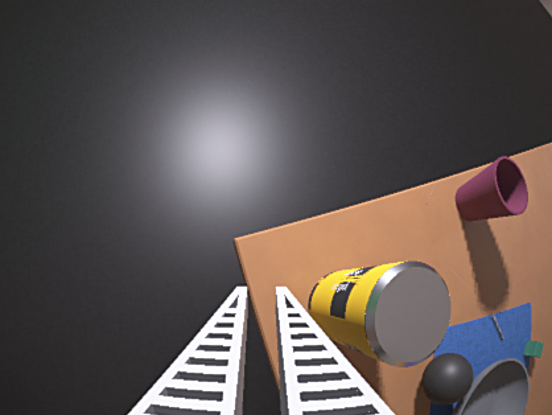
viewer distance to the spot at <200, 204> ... 89 cm.
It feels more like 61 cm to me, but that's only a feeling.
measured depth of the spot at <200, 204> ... 89 cm.
